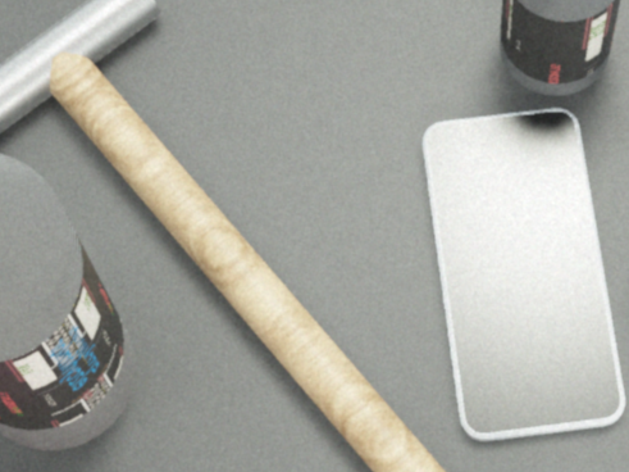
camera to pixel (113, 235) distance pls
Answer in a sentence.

Relative to the camera, pixel (113, 235) sits at a depth of 0.964 metres.

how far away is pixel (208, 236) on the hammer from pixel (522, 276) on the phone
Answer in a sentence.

Measured point to point, pixel (522, 276) on the phone and pixel (208, 236) on the hammer are 0.15 metres apart.

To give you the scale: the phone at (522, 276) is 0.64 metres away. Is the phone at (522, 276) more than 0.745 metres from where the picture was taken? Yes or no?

no

